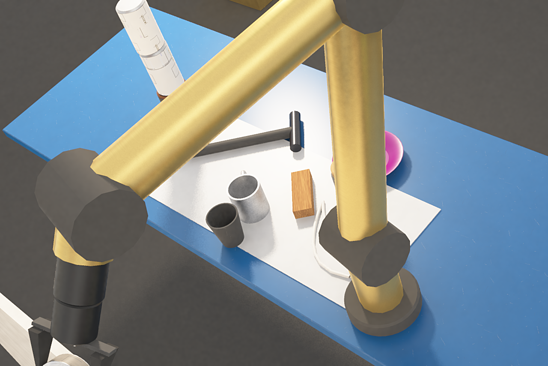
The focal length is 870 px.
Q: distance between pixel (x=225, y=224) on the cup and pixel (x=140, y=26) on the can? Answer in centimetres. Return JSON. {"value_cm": 45.5}
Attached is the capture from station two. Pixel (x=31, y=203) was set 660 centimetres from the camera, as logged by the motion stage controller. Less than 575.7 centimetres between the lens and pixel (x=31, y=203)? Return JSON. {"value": false}
